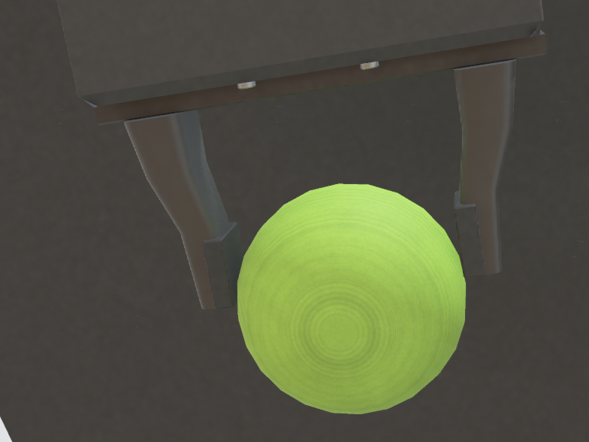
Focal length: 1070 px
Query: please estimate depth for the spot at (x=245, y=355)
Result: It's about 56.5 centimeters away.
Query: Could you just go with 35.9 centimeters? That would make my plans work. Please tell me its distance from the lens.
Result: Its depth is about 56.5 centimeters.
